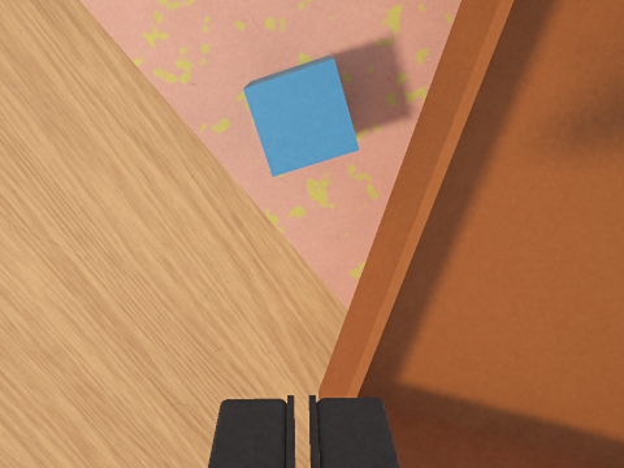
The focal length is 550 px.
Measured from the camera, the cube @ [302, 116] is 181mm away.
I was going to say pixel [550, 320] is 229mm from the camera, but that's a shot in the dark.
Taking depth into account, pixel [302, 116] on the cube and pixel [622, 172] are 129mm apart.
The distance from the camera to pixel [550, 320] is 241mm.
